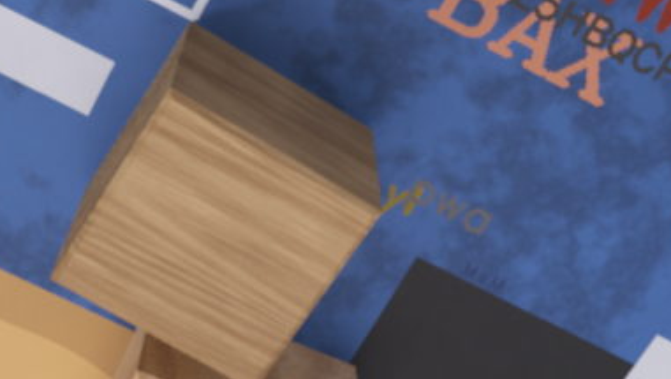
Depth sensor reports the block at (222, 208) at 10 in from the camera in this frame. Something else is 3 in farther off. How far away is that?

13 in

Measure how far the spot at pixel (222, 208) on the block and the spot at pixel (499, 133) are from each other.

3 in

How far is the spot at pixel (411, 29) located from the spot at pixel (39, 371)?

5 in

